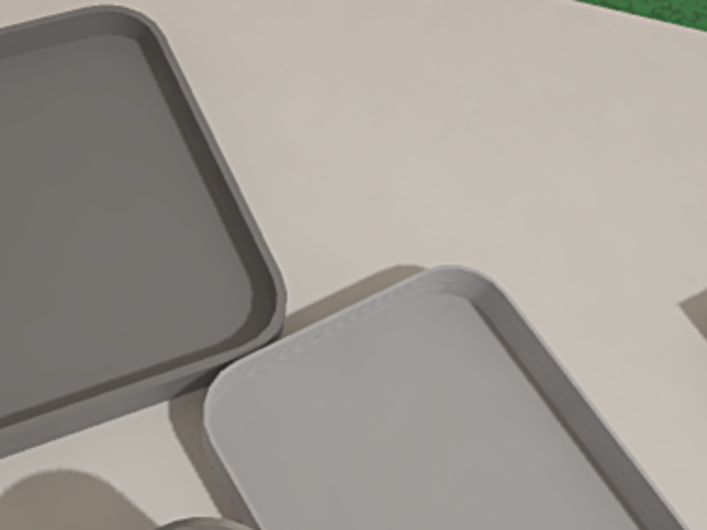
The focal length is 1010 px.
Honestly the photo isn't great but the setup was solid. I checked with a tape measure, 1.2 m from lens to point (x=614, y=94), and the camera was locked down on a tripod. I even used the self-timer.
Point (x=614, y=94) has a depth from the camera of 1.2 m.
